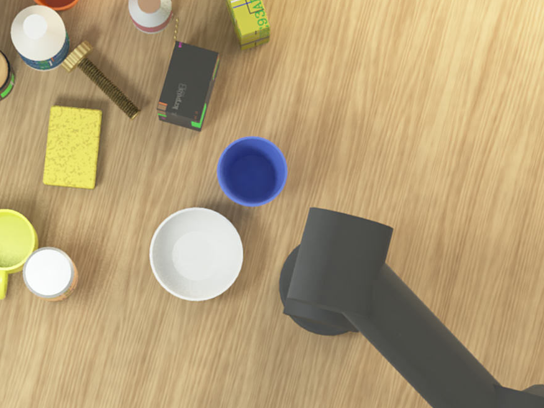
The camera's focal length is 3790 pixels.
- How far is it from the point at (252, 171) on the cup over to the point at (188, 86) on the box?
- 0.7 feet
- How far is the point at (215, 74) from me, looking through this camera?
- 16.3 feet
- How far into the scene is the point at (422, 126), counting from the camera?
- 16.5 feet
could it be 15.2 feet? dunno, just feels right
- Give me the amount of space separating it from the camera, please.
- 16.5 feet
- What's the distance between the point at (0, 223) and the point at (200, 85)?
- 1.2 feet
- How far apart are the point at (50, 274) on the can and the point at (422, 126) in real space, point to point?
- 1.8 feet
